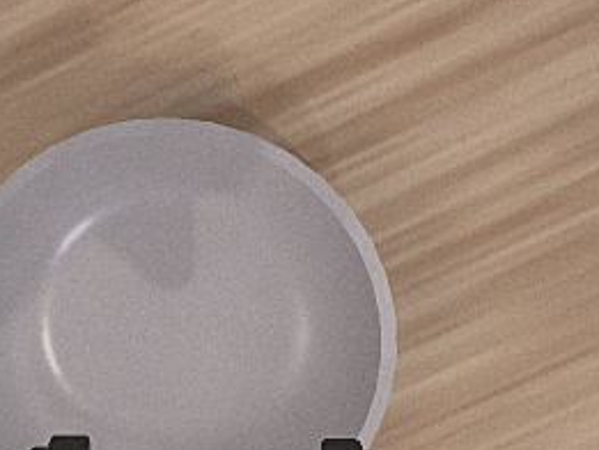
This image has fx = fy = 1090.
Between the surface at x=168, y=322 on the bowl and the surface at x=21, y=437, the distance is 0.04 m.
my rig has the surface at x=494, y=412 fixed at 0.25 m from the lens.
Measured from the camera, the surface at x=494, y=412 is 0.25 m away.
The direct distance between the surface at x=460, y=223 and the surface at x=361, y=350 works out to 0.04 m.
